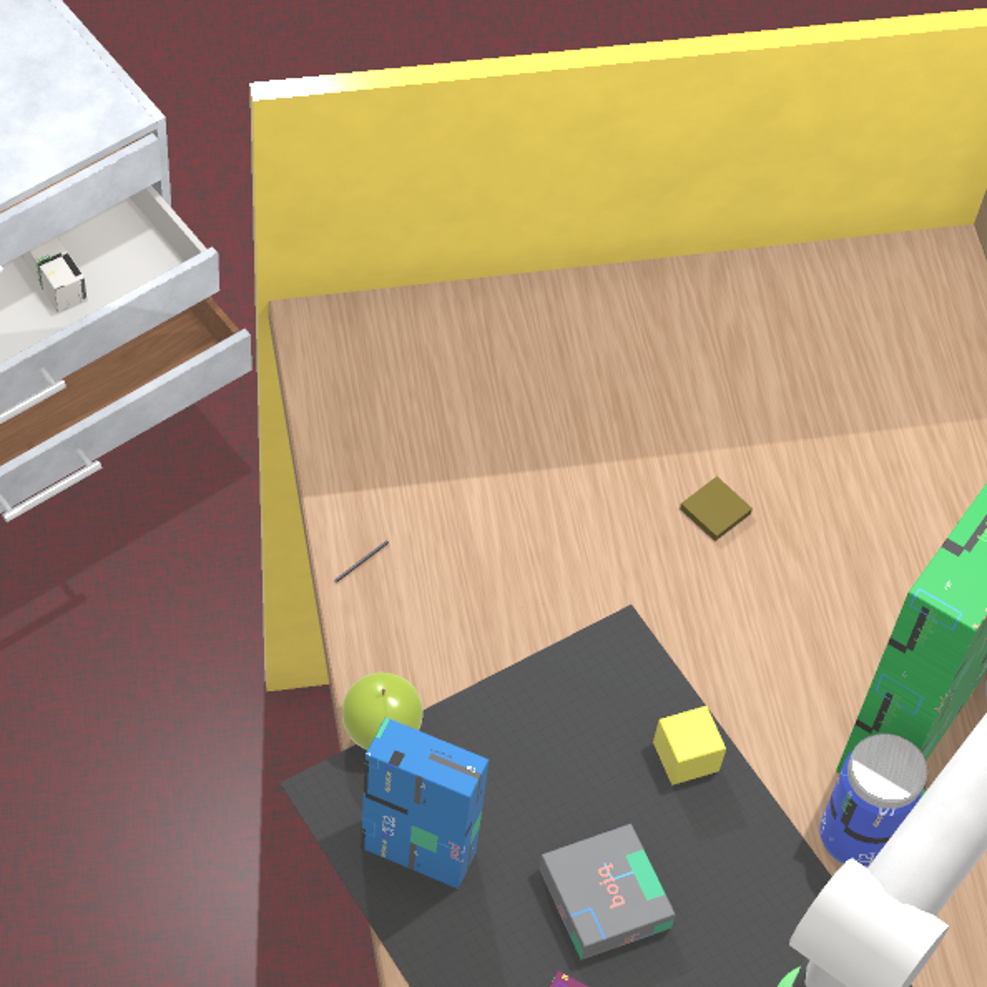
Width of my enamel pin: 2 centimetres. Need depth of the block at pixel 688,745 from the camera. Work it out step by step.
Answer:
Physical size ≈ 5.3 cm
Edges: (658, 754), (719, 736)
Size in pixels = √((719 - 658)² + (754 - 736)²) = 64 px
Focal length ≈ 2540 px
Depth = focal length × physical size / size in pixels = 2540 × 5.3 / 64 = 210.3 cm
